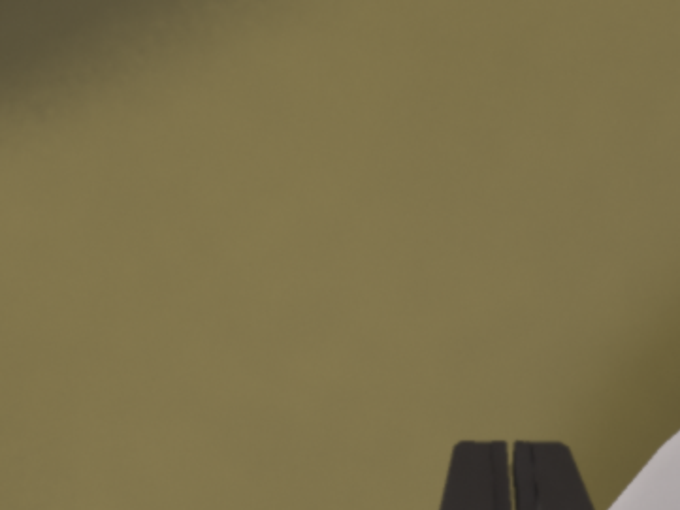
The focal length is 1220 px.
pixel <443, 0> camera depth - 17.2cm
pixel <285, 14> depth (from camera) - 17.5cm
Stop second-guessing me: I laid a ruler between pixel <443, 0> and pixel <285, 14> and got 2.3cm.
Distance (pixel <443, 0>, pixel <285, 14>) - 2.3cm
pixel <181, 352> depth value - 21.1cm
